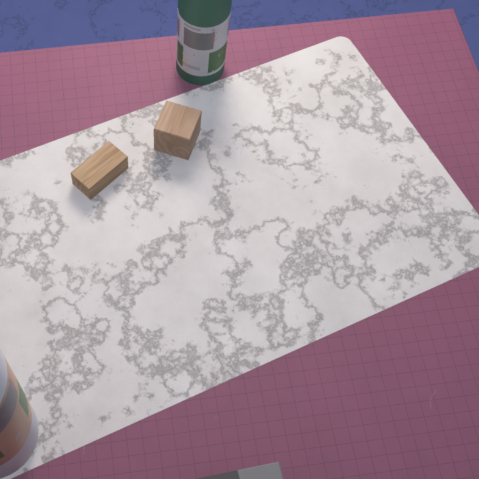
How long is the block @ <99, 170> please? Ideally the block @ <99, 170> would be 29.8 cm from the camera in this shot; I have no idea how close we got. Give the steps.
Depth ≈ 74.4 cm
Edges: (78, 188), (121, 151)
Apparent size = √((121 - 78)² + (188 - 151)²) = 57 px
Focal length ≈ 780 px
True size = depth · apparent size / focal length = 74.4 · 57 / 780 = 5.4 cm
